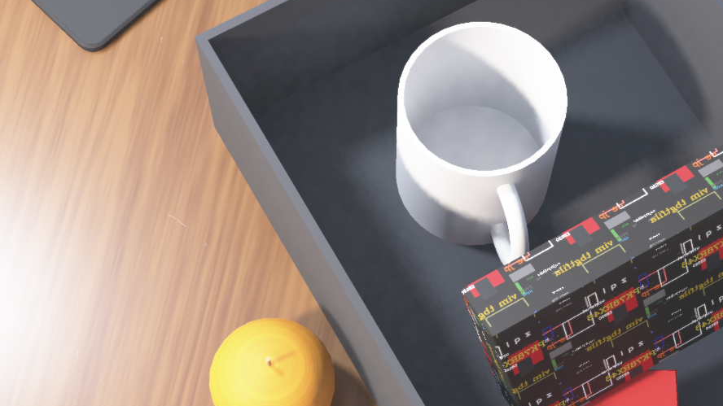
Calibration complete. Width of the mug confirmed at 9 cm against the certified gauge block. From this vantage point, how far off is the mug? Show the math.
True span = 9.0 cm (as stated)
Opposite edges: (397, 118), (554, 157)
Apparent span = √((554 − 397)² + (157 − 118)²) = 162 px
Focal length ≈ 1730 px
Distance = focal length × true span ÷ apparent span = 1730 × 9.0 ÷ 162 = 96.1 cm
